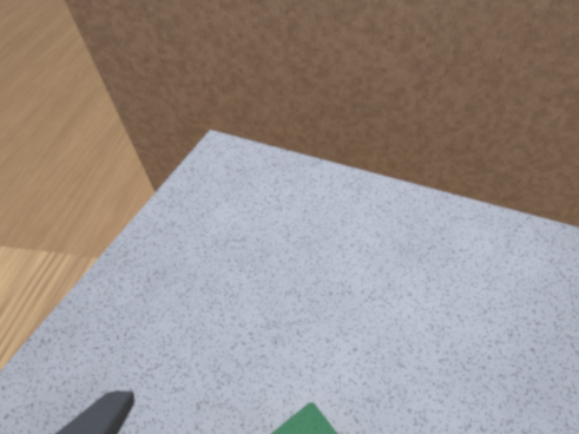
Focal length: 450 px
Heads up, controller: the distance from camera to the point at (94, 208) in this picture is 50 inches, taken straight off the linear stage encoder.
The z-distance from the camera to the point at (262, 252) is 11.9 inches.
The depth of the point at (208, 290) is 11.3 inches.
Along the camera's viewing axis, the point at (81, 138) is 57.8 inches out.
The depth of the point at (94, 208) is 50 inches.
